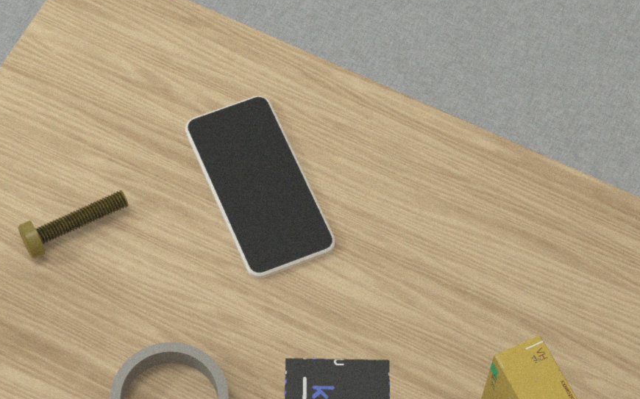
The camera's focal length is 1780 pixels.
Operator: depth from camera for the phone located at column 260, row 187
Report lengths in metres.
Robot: 1.5 m
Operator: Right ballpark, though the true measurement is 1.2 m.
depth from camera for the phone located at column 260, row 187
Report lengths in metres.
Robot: 1.2 m
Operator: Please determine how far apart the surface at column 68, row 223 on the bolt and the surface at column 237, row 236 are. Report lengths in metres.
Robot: 0.1 m
